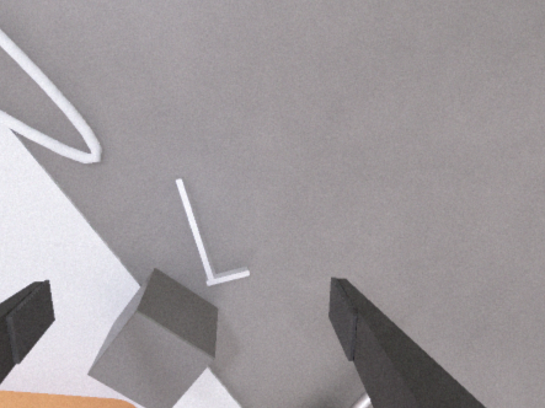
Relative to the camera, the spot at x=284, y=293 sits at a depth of 26 cm.
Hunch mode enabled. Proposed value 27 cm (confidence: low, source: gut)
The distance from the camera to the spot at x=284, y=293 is 26 cm.
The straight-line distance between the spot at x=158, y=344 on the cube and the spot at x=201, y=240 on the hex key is 7 cm.
